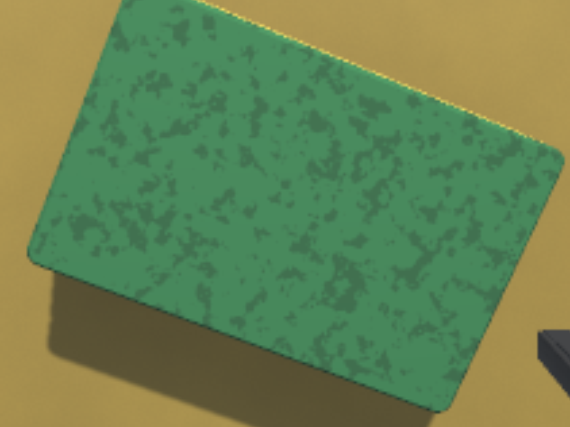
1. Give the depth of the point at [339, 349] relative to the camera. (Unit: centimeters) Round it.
17 cm.
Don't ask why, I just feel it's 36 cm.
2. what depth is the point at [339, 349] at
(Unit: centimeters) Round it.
17 cm.
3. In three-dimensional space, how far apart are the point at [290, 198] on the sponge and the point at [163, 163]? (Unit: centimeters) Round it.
3 cm.
